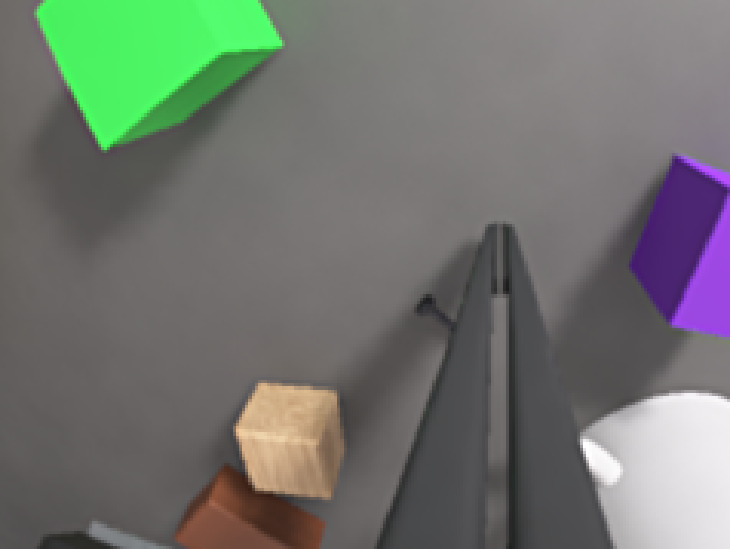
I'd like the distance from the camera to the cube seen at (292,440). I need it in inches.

Close to 6.6 in.

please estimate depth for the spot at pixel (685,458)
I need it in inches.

That's 5.6 in.

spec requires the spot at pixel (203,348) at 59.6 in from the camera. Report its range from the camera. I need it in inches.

It's about 7.6 in away.

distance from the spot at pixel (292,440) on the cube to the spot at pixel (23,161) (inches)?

Somewhere around 5.6 in.

